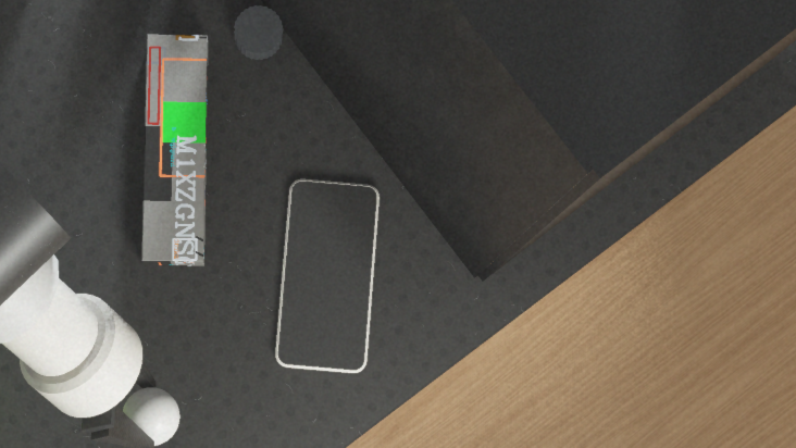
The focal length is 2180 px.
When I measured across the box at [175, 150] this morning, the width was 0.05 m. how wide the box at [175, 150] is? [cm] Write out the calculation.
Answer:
Physical span: about 5.0 cm (from the question)
There's nothing to calculate: the width is 5.0 cm.
